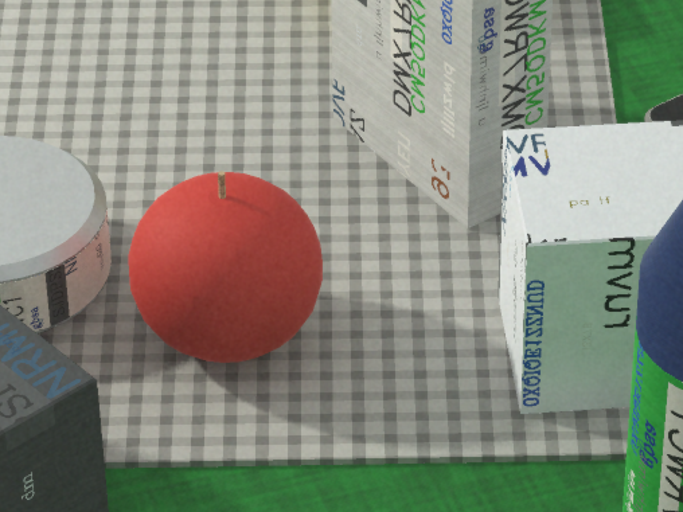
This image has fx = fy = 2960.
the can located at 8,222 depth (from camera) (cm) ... 106.6
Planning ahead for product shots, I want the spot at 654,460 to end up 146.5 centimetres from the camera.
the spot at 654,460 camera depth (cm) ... 90
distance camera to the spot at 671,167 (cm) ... 101.9
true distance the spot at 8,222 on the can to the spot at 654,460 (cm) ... 28.1
